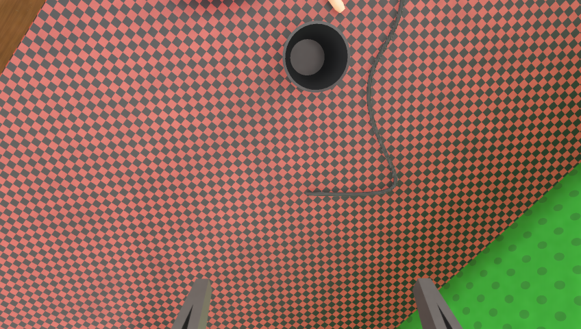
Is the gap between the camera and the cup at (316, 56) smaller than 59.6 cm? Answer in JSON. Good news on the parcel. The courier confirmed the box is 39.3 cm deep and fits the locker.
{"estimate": true}

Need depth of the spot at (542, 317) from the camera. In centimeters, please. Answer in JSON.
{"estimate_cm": 48}

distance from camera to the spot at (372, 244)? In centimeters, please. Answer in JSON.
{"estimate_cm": 54.8}

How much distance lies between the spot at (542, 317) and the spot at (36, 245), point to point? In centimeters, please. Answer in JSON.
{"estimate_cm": 76}

